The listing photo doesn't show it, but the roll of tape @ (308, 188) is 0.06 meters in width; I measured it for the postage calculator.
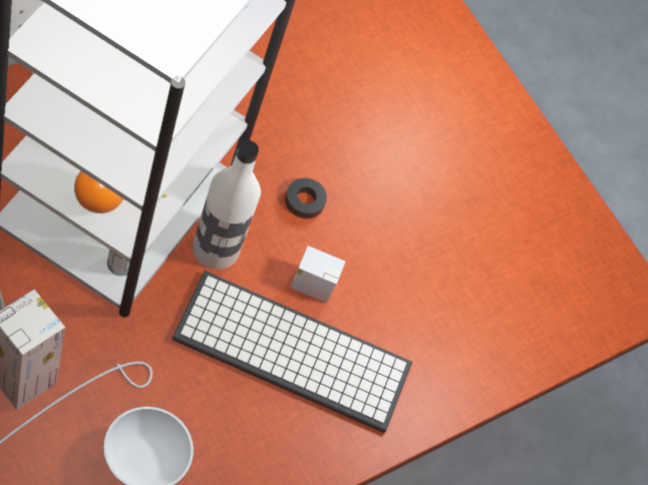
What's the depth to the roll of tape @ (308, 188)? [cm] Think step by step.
True size = 6.0 cm (given)
Opposite edges: (288, 189), (323, 207)
Size in pixels = sqrt((323 - 288)^2 + (207 - 189)^2) = 39 px
Focal length ≈ 1530 px
Depth = focal length * true size / size in pixels = 1530 * 6.0 / 39 = 235.4 cm
